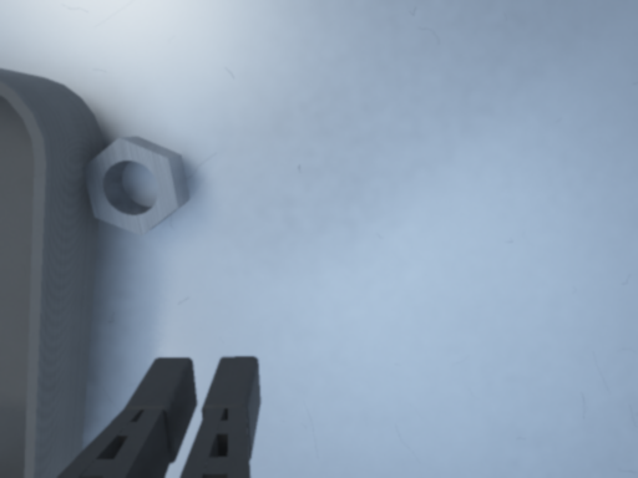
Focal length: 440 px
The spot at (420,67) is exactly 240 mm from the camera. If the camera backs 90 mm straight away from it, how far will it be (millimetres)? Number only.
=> 330
